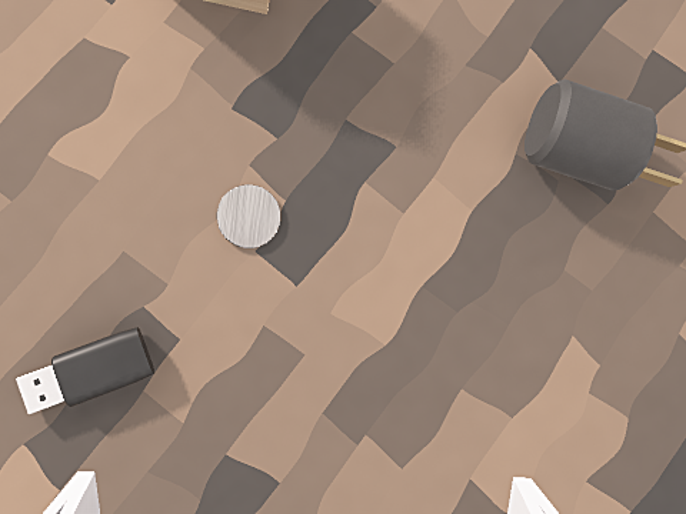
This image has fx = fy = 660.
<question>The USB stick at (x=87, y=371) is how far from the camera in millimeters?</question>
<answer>200 millimetres</answer>
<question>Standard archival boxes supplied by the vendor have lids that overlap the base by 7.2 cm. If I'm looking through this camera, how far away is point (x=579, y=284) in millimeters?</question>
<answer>239 millimetres</answer>
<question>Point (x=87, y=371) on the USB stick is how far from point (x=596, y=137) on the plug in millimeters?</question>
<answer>177 millimetres</answer>
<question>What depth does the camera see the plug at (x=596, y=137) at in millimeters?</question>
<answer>216 millimetres</answer>
